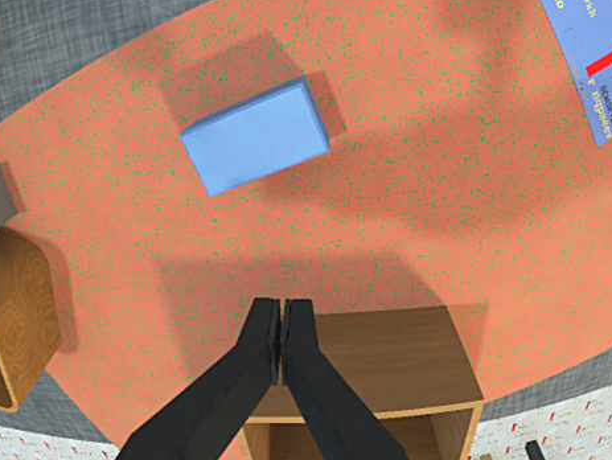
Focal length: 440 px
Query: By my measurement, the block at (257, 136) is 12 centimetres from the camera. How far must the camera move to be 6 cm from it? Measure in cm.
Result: 6 cm
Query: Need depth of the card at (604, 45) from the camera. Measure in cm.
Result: about 12 cm
